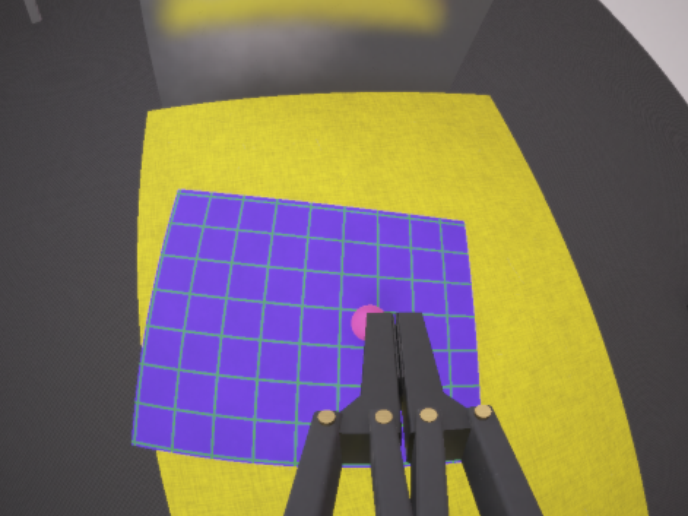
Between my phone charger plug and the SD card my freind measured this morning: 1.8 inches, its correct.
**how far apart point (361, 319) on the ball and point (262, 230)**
My estimate is 6.5 inches.

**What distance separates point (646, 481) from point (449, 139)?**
My estimate is 73.4 inches.

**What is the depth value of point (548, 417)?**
Its depth is about 16.5 inches.

